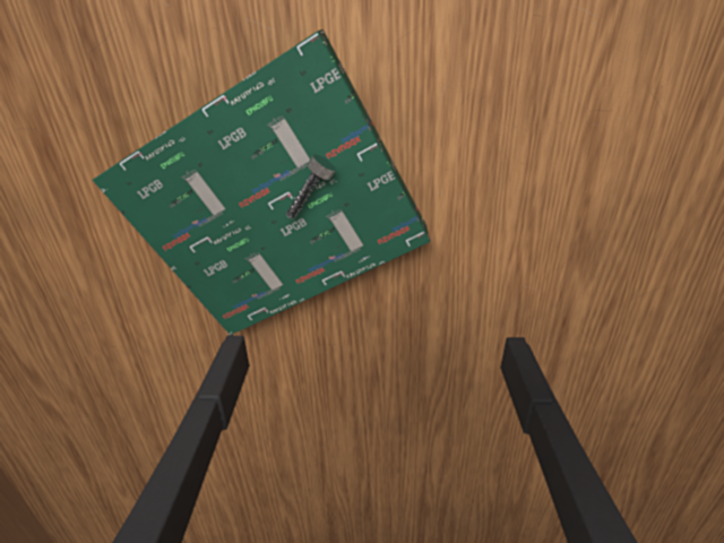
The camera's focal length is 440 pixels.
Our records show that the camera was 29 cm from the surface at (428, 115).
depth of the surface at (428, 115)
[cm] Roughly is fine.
29 cm

